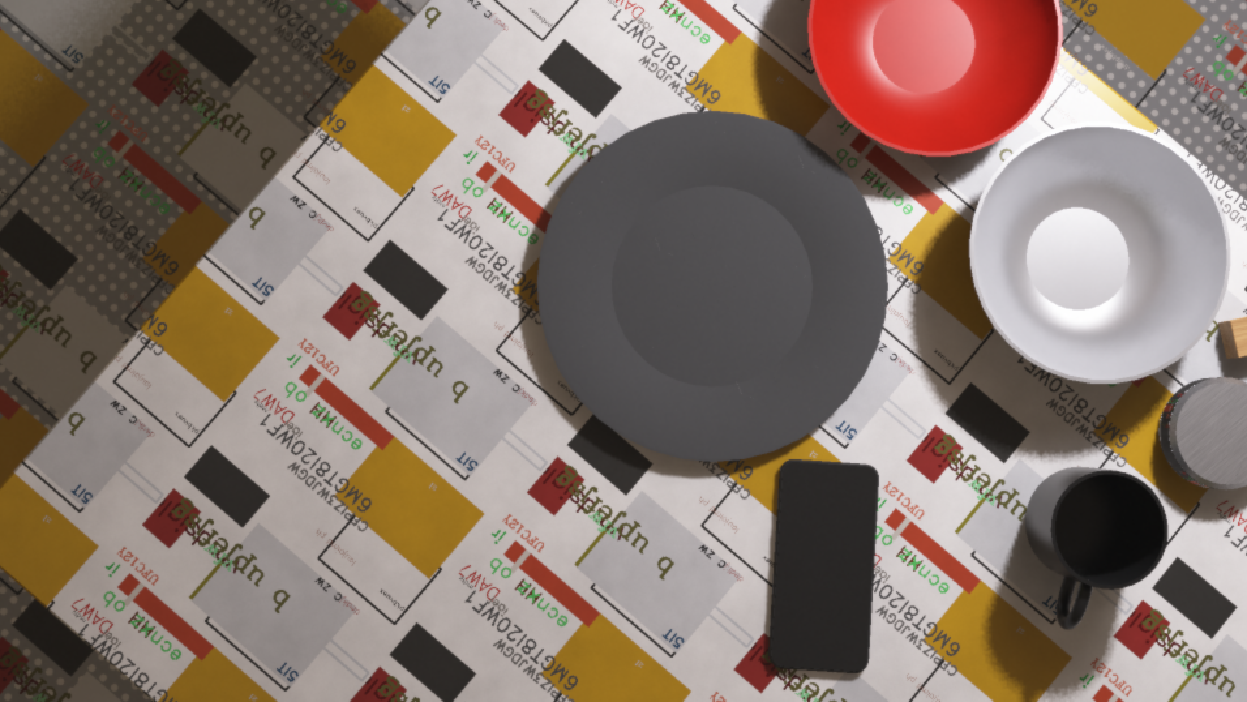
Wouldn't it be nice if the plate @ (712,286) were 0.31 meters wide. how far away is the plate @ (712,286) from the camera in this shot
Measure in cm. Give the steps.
Actual span: about 26.7 cm
Endpoints: (588, 162), (835, 408)
Apparent span = sqrt((835 - 588)^2 + (408 - 162)^2) = 349 px
Focal length: about 1910 px
Depth = focal length * actual span / apparent span = 1910 * 26.7 / 349 = 146.1 cm
